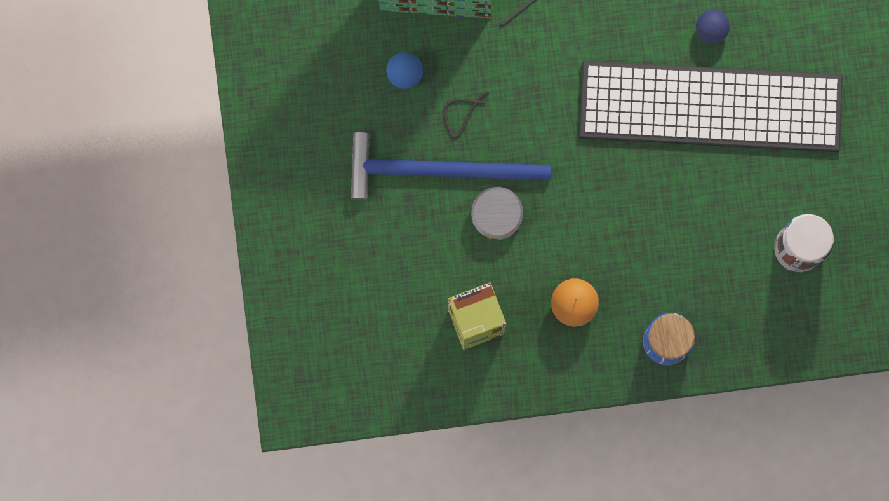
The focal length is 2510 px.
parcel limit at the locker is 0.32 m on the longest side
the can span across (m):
0.08
